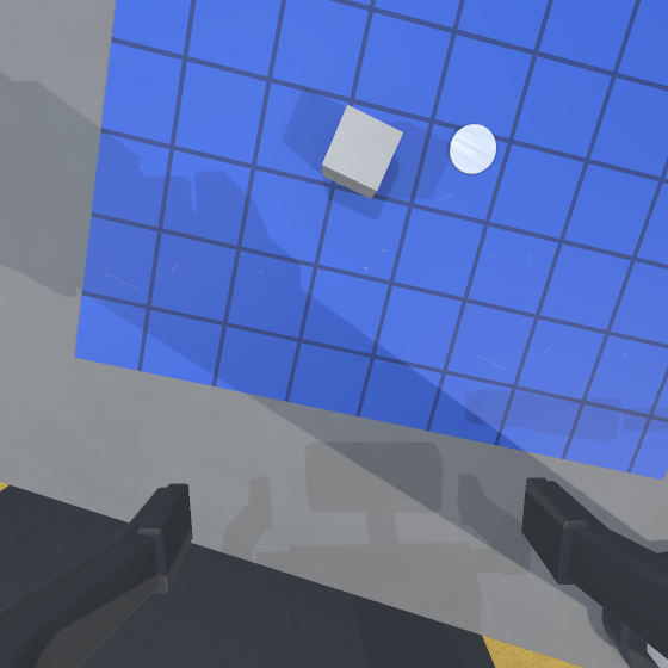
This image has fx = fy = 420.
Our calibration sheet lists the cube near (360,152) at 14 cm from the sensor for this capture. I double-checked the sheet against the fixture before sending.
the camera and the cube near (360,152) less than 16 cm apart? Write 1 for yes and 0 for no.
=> 1
